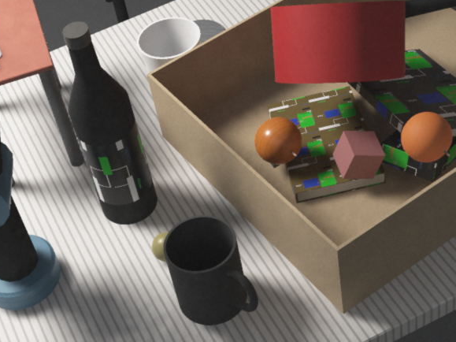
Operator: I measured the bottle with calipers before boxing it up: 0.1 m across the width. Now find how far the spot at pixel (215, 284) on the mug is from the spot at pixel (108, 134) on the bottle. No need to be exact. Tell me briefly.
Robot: I get 0.31 m.
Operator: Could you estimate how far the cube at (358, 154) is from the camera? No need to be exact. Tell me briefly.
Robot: It's 1.68 m away.
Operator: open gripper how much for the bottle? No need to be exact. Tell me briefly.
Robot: From what you told me, 0.1 m.
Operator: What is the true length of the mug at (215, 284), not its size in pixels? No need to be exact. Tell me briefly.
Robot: 0.18 m.
